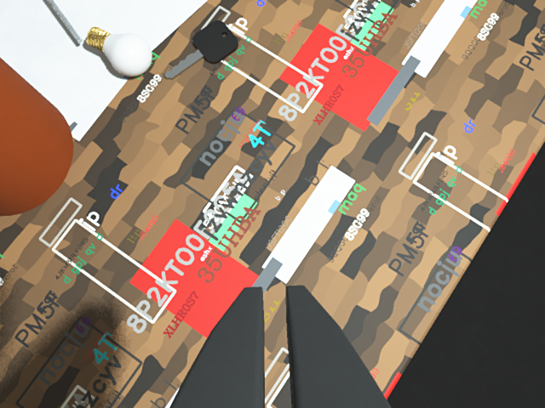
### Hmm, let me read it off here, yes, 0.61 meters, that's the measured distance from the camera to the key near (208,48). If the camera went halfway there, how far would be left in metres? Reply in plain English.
Going by the figure you gave, it's 0.305 meters.

